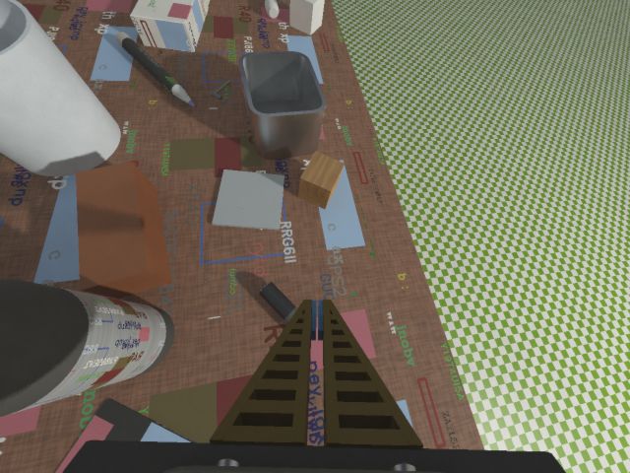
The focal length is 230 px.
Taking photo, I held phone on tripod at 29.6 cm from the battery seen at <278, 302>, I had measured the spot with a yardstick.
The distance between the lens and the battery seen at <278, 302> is 29.6 cm.
